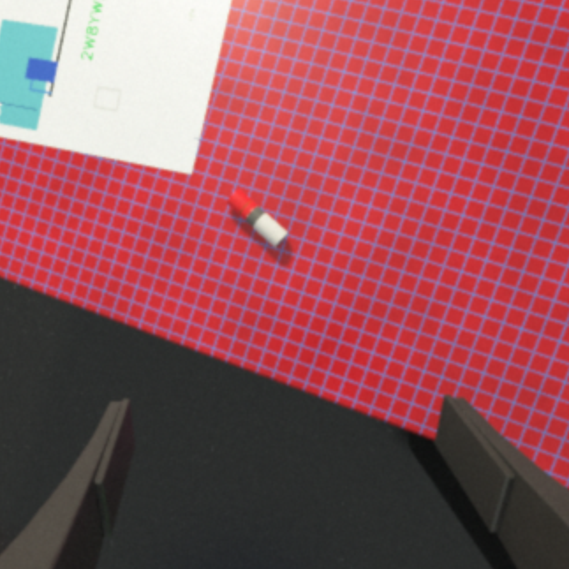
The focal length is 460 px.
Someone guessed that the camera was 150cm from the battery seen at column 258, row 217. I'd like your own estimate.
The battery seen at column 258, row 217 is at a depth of 34.4cm.
